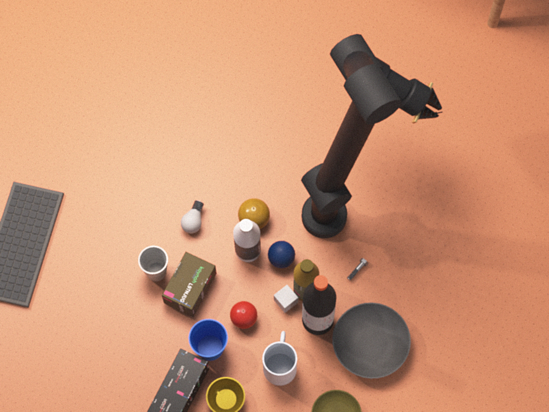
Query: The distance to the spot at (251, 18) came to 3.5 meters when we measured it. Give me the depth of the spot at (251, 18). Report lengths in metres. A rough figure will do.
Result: 3.5
